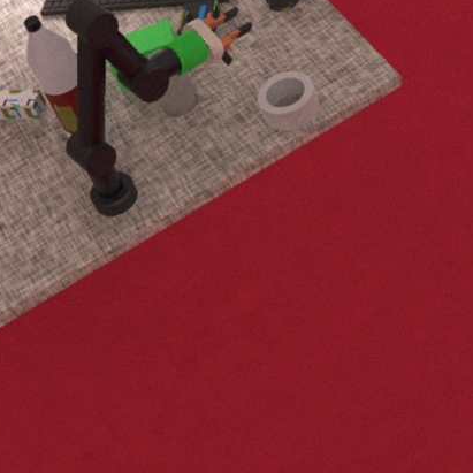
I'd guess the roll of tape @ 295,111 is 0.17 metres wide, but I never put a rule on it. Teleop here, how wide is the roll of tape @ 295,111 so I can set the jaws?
0.1 metres.
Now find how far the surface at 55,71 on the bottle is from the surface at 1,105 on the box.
0.29 metres.
